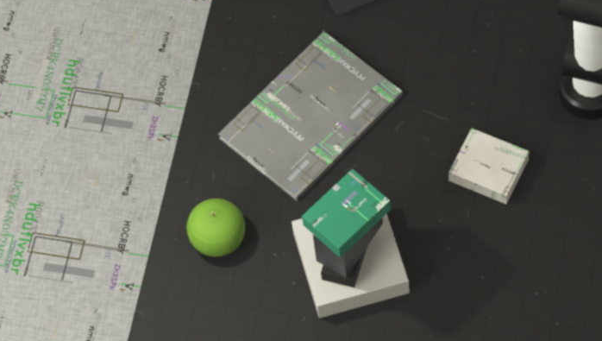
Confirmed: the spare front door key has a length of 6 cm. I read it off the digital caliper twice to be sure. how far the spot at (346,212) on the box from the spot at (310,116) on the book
Approx. 28 cm.
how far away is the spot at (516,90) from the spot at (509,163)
Approx. 13 cm.
